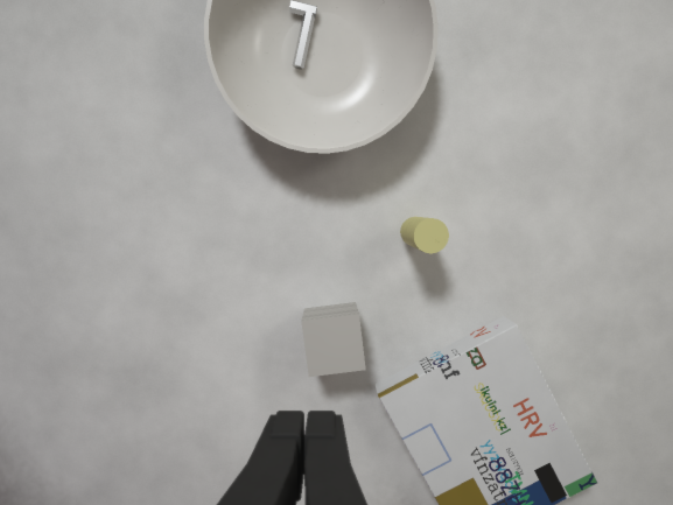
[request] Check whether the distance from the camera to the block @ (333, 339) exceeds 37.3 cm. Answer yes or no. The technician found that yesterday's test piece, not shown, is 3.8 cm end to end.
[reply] No
